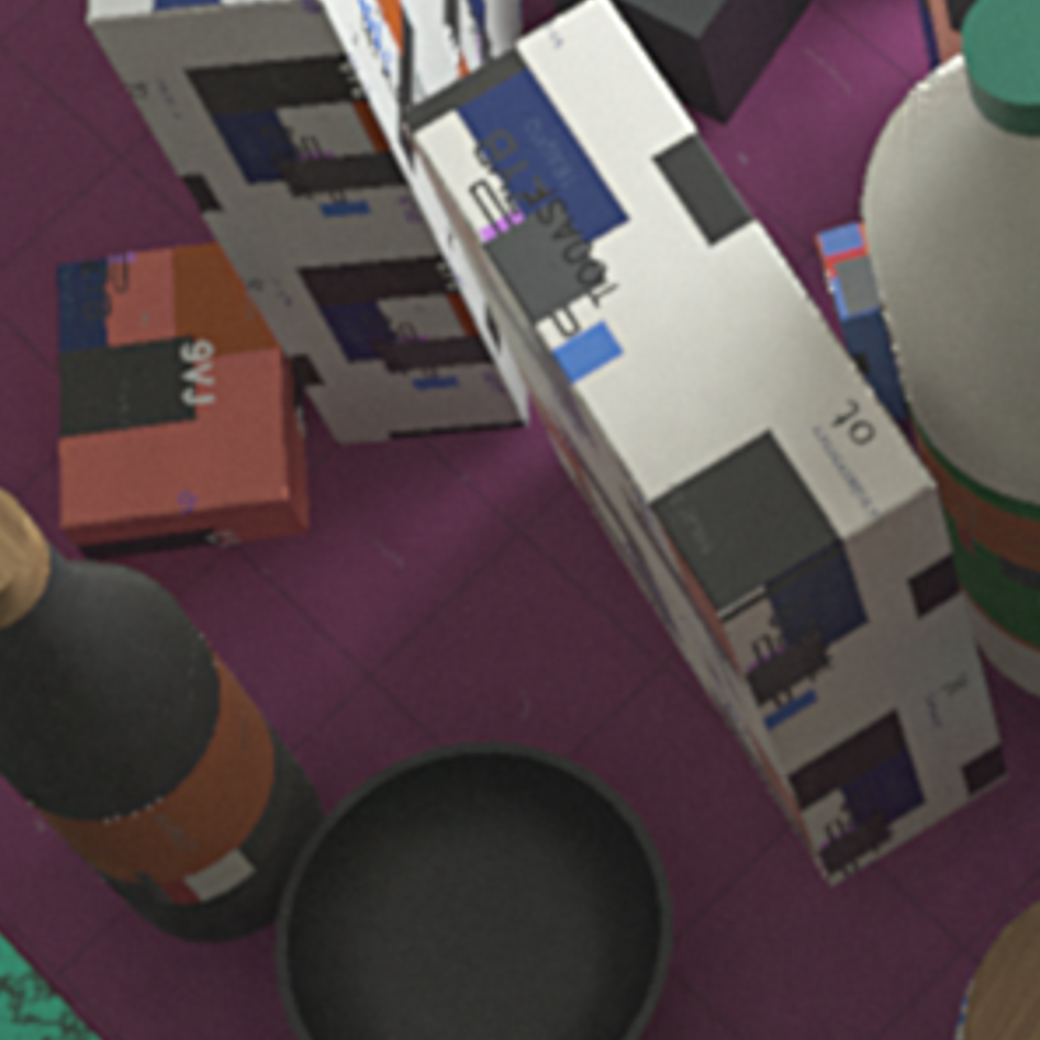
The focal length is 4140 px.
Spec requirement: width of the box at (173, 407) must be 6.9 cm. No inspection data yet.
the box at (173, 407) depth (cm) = 116.8
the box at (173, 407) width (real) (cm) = 6.8
